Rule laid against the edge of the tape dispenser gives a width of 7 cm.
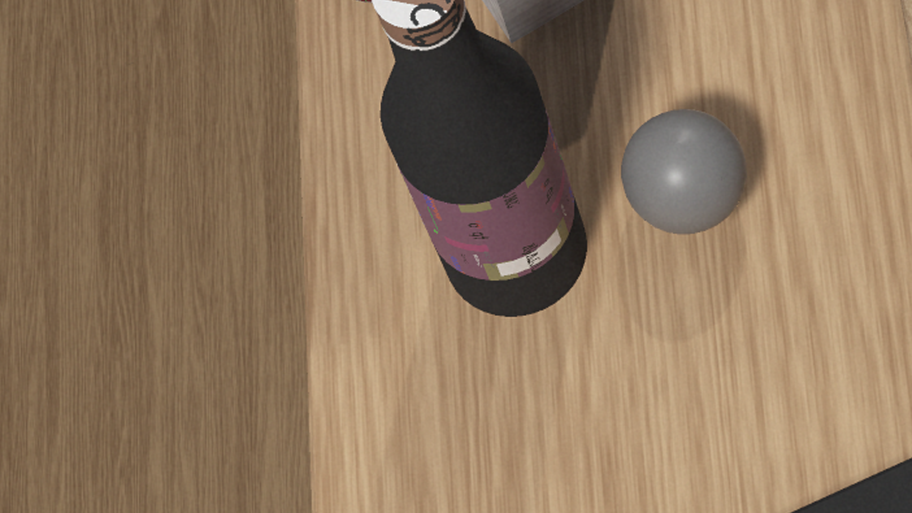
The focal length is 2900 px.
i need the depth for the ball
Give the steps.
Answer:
Actual size ≈ 5.0 cm
Opposite edges: (621, 172), (746, 172)
Apparent size = 746 - 621 = 125 px
Distance from the camera = focal length · actual size / apparent size = 2900 · 5.0 / 125 = 116.0 cm
